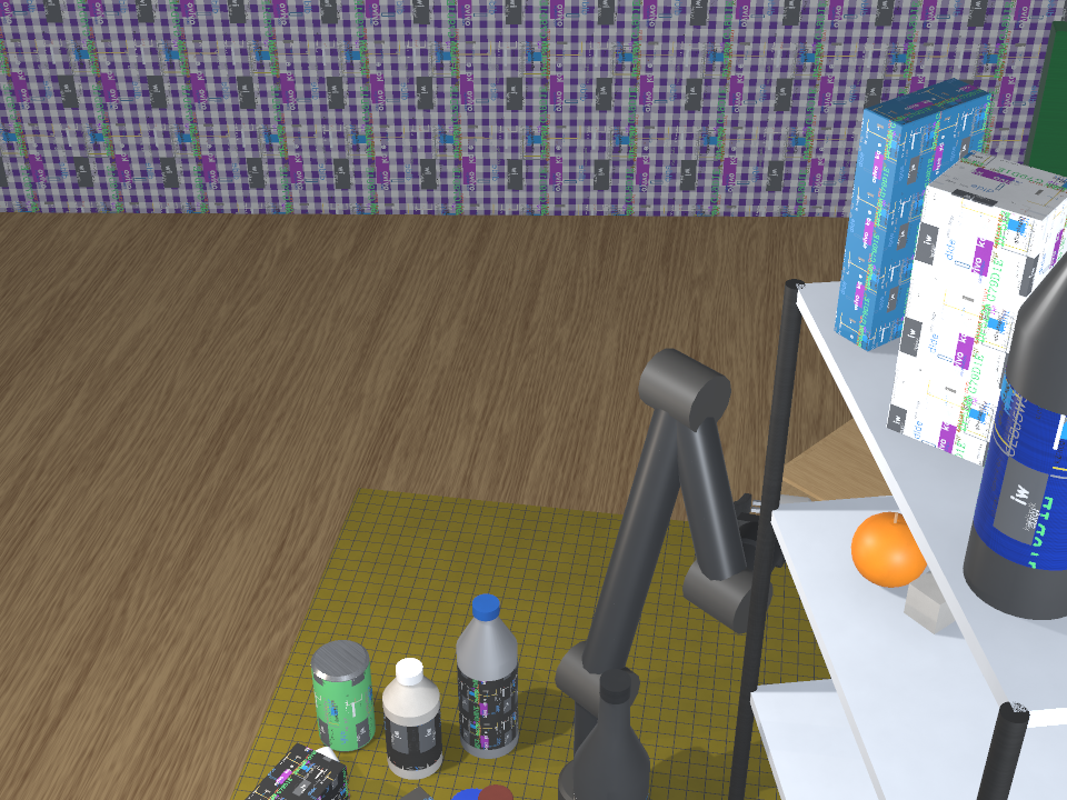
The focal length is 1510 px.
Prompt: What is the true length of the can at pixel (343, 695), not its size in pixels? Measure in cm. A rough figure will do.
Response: 13

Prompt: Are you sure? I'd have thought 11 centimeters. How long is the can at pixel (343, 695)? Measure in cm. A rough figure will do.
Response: 13

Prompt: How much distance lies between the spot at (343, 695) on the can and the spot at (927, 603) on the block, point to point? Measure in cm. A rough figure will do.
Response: 73

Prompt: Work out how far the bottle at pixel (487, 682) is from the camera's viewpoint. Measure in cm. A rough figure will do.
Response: 167

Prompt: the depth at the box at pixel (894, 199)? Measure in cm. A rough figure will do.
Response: 108

